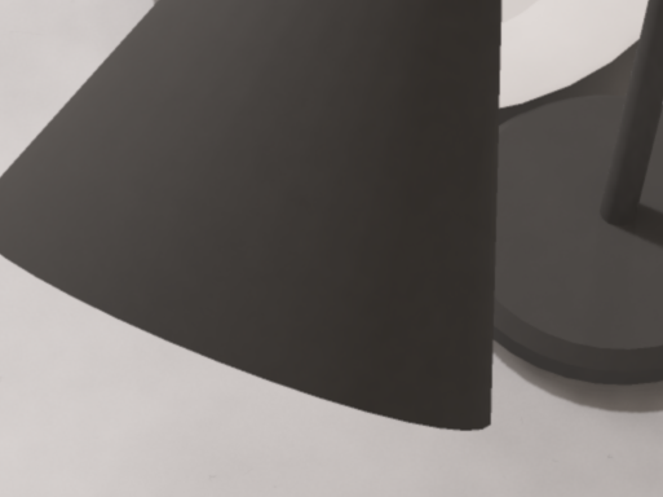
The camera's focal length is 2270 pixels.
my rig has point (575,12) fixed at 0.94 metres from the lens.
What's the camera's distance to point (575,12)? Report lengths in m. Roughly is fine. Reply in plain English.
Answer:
It's 0.94 metres away.
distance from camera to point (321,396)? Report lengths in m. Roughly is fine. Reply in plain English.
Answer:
Depth: 0.46 metres.
